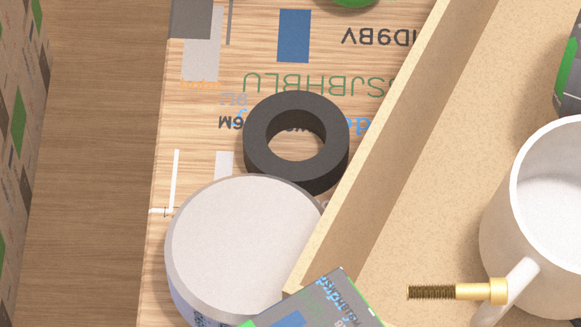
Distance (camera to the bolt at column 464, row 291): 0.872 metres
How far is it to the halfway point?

0.436 metres

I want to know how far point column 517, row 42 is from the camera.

1.08 metres

